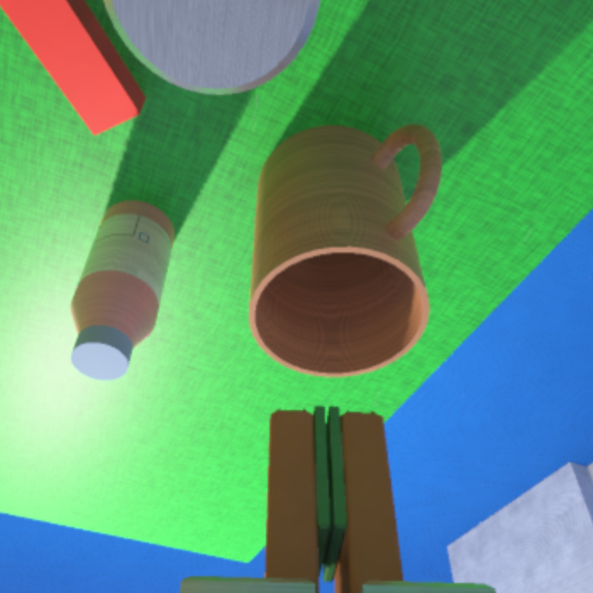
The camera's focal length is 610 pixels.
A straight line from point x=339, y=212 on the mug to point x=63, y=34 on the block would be 160 millimeters long.
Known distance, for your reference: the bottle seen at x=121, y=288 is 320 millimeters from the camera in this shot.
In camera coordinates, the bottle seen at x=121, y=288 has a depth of 320 millimeters.
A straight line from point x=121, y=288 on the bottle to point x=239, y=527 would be 431 millimeters long.
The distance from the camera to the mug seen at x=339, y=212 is 284 millimeters.
